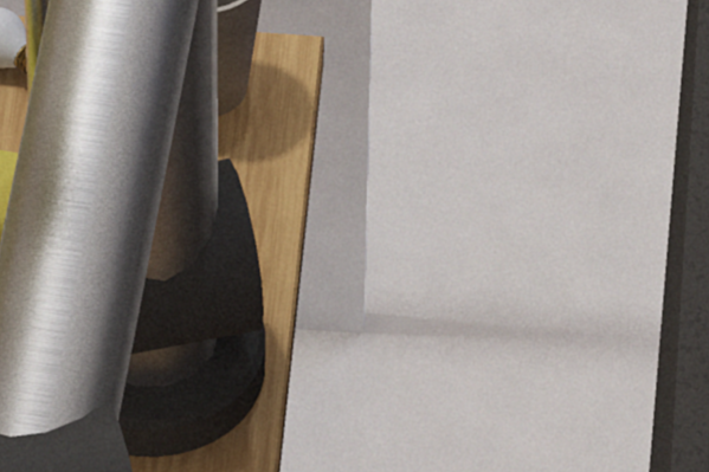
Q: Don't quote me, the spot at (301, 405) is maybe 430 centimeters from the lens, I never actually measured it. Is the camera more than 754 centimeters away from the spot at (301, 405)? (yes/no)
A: No
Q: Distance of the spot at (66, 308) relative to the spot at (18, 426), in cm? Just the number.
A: 7
